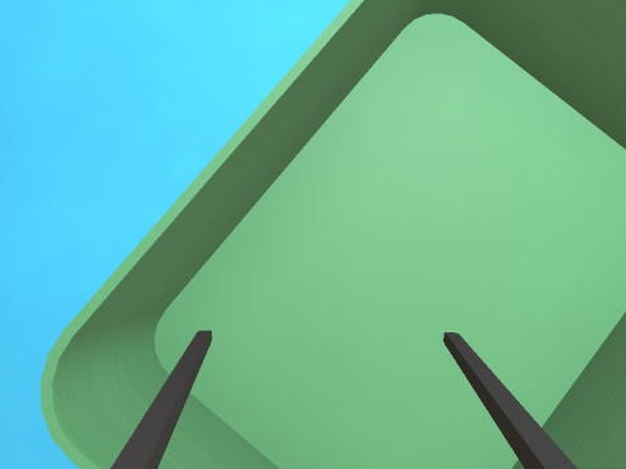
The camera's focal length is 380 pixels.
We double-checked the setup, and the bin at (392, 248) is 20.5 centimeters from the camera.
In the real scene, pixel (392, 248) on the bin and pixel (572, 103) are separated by 13 centimeters, point to point.
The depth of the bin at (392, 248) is 20.5 centimeters.
